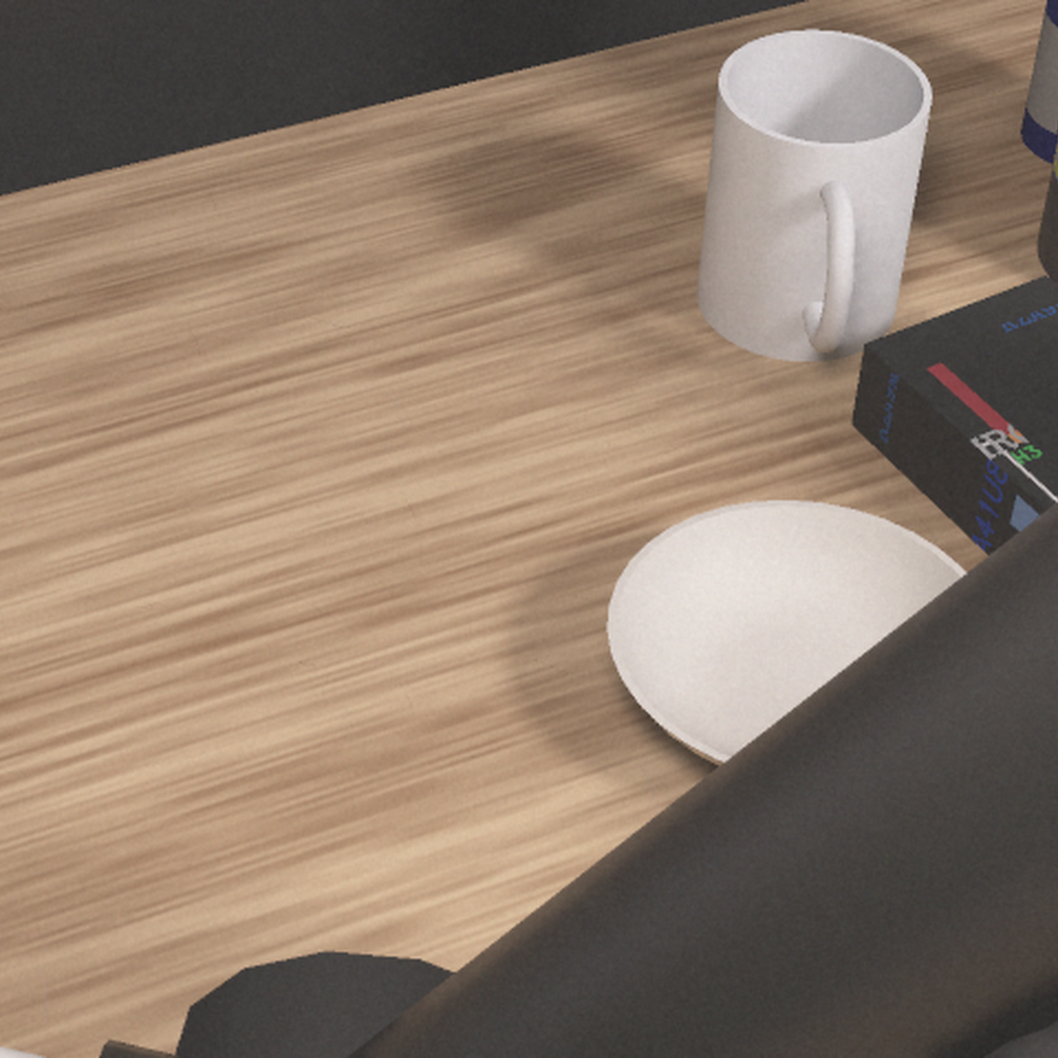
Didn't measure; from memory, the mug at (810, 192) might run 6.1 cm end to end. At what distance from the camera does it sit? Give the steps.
Real size ~ 12.7 cm
Endpoints: (780, 359), (834, 33)
Size in the image = sqrt((834 - 780)**2 + (359 - 33)**2) = 330 px
Focal length ~ 2540 px
Depth = focal length * real size / size in the image = 2540 * 12.7 / 330 = 97.8 cm
